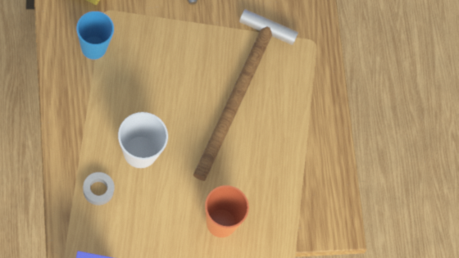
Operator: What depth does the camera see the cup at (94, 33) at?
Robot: 3.19 m
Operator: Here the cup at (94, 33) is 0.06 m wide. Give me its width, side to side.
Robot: 0.06 m
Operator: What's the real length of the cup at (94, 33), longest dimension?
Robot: 0.08 m
